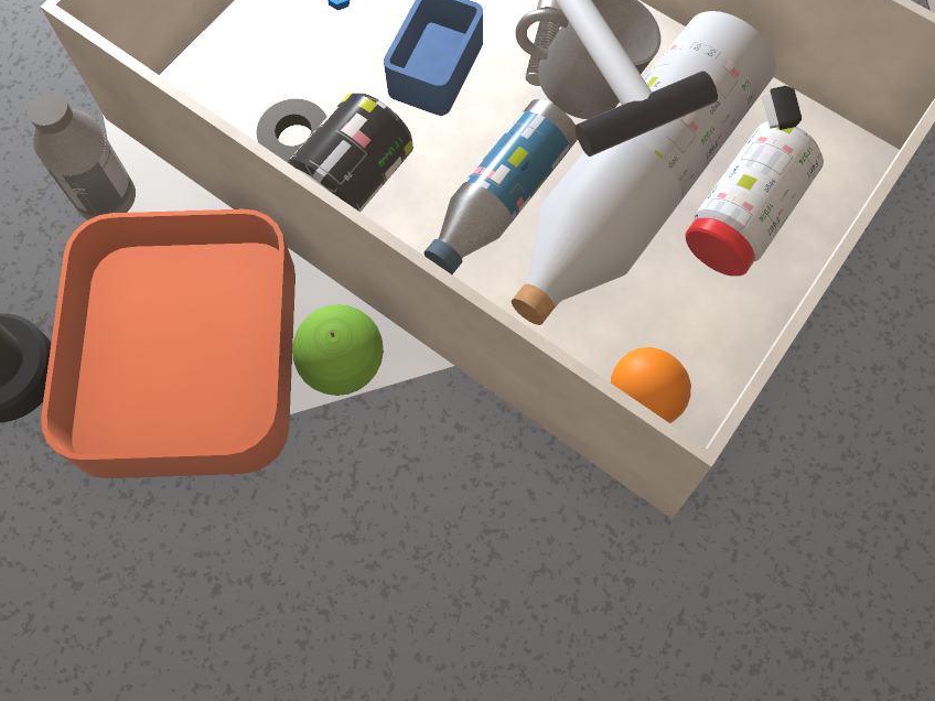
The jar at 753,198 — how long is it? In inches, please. 5.4 inches.
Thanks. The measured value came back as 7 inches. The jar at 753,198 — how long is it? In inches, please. It's 7 inches long.
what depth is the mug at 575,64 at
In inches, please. Depth: 49.3 inches.
